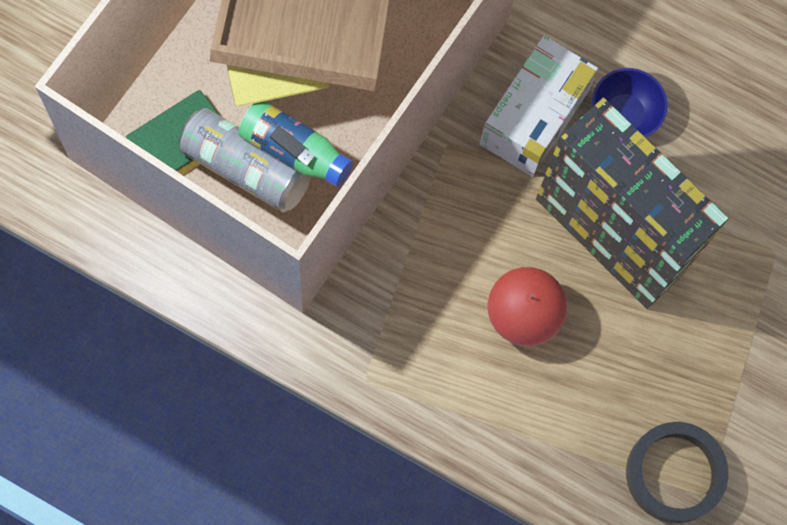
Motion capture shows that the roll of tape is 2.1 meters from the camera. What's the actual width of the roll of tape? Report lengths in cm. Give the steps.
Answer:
Distance from the camera: about 210.0 cm (given)
Edges: (631, 495), (722, 449)
Size in pixels = sqrt((722 - 631)^2 + (495 - 449)^2) = 102 px
Focal length: about 1710 px
True size = distance from the camera * size in pixels / focal length = 210.0 * 102 / 1710 = 12.5 cm
